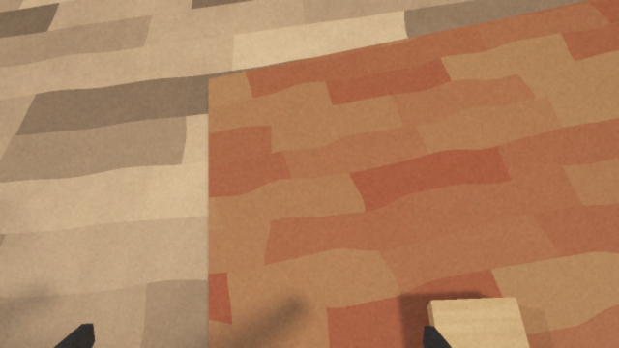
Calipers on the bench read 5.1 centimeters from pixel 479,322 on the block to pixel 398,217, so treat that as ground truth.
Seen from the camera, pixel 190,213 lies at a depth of 18.3 centimeters.
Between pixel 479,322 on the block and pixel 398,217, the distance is 5.1 centimeters.
